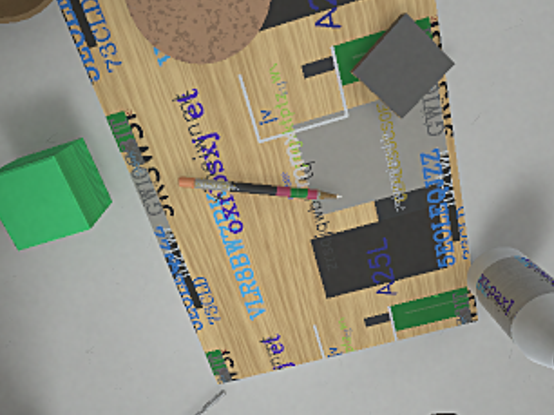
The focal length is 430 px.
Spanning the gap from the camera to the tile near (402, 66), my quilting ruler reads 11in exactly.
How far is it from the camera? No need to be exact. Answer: 11in
